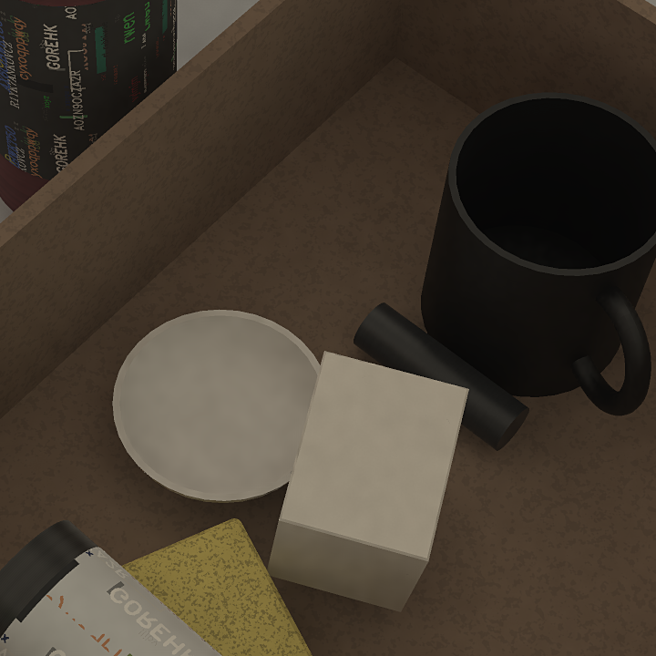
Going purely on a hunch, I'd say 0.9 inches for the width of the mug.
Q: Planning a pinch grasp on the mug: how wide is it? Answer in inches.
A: 3.4
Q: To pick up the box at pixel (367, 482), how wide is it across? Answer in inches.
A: 2.1
